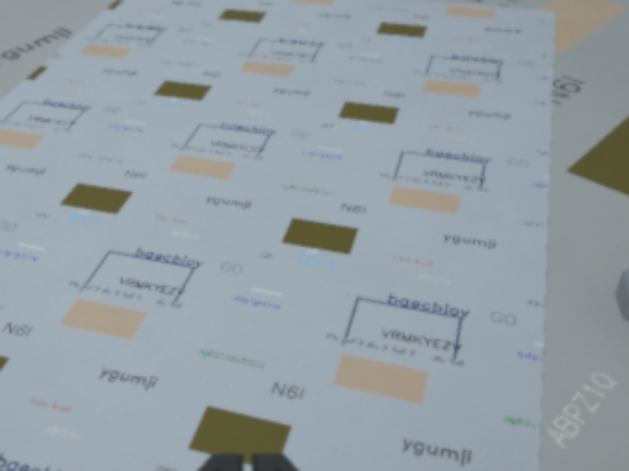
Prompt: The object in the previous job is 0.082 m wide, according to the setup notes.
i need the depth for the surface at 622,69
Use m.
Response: 0.314

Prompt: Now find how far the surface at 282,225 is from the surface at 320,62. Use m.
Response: 0.112

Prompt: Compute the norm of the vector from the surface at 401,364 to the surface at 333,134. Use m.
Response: 0.11

